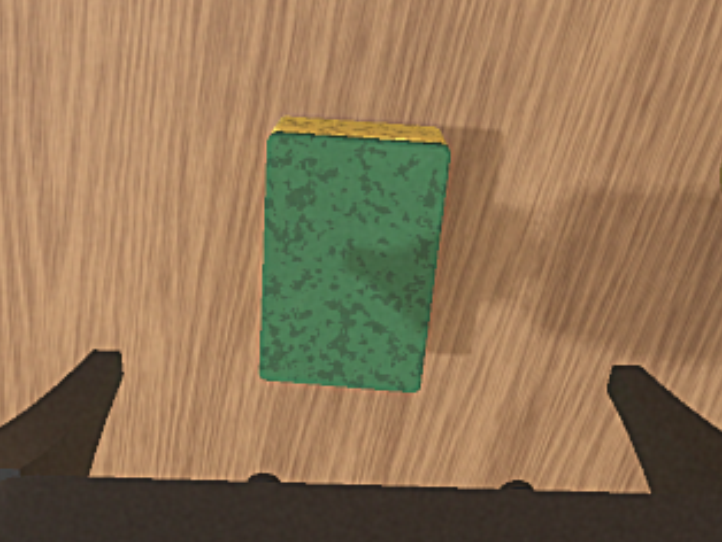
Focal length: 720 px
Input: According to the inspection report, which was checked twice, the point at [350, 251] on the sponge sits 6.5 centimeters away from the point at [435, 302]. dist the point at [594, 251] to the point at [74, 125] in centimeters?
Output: roughly 21.8 centimeters
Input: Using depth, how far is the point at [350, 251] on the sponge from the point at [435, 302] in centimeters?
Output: 6.5 centimeters
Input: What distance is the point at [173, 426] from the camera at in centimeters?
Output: roughly 33.8 centimeters
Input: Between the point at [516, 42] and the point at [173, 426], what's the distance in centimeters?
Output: roughly 22.5 centimeters
